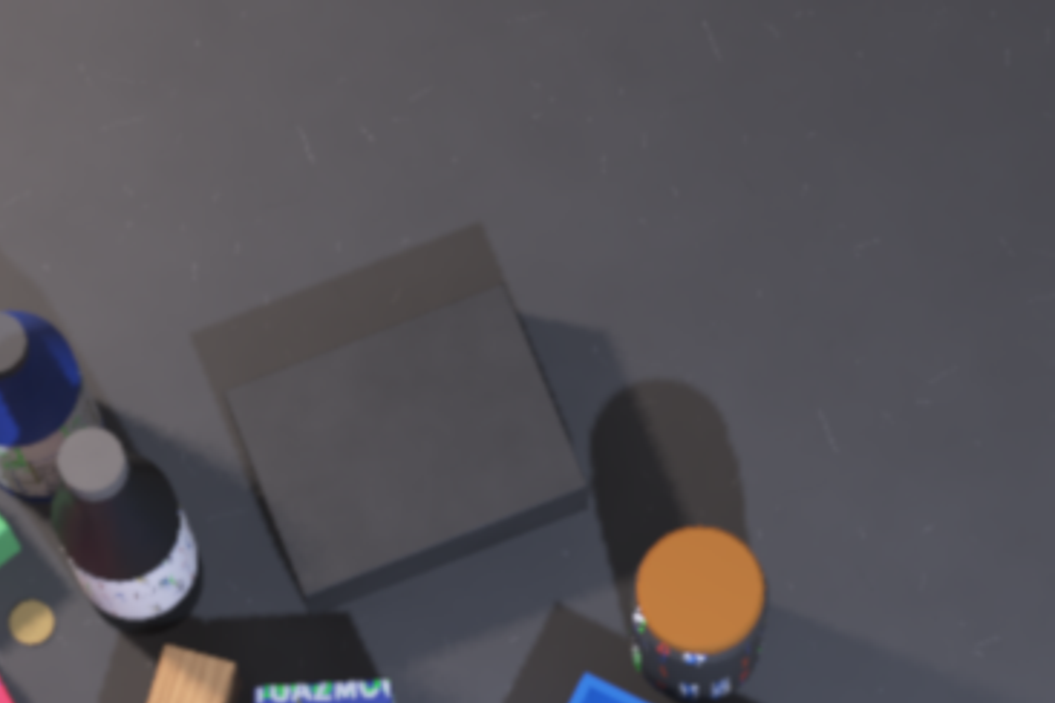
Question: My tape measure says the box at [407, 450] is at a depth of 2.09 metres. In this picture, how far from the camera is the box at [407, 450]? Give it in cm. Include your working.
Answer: Depth = 209.0 cm (as stated)
Answer: 209.0 cm
